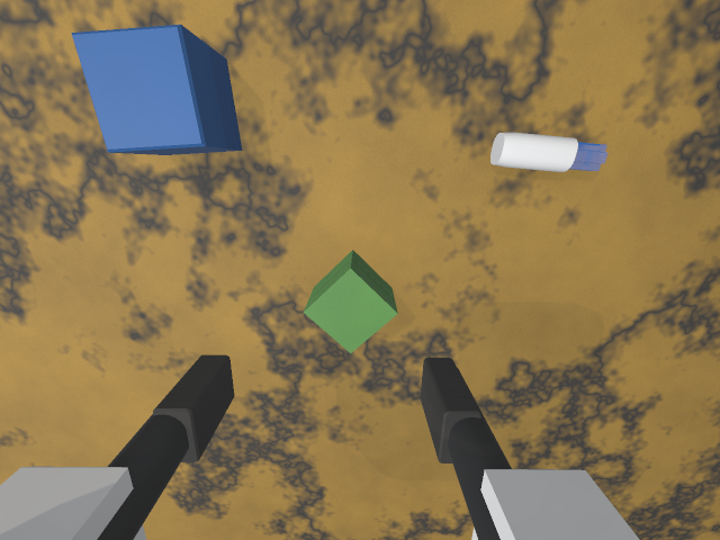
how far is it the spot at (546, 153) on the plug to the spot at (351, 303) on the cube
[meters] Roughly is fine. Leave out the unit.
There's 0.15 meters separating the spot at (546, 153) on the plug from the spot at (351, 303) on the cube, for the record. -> 0.15
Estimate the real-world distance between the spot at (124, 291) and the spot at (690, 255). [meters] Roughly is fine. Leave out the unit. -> 0.43
